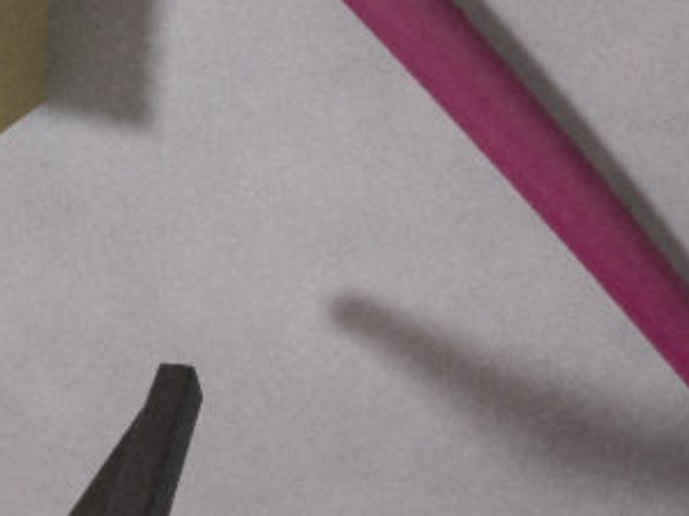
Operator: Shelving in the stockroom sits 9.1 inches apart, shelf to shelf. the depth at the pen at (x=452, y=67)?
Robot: The camera is 3.5 inches from the pen at (x=452, y=67).
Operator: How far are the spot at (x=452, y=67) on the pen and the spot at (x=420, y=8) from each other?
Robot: About 0.3 inches.
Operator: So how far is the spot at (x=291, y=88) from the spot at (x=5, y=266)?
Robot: It comes to 2.7 inches.
